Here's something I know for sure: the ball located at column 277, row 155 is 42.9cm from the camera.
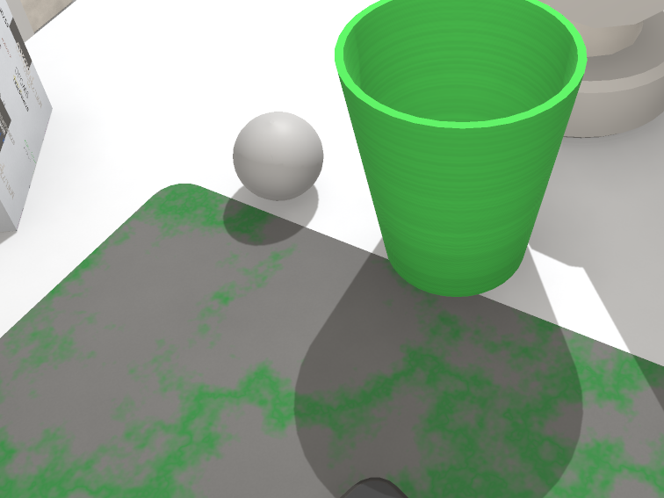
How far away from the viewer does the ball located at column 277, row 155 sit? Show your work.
Distance = 42.9 cm (as stated)
No estimate is needed, so the answer is 42.9 cm.
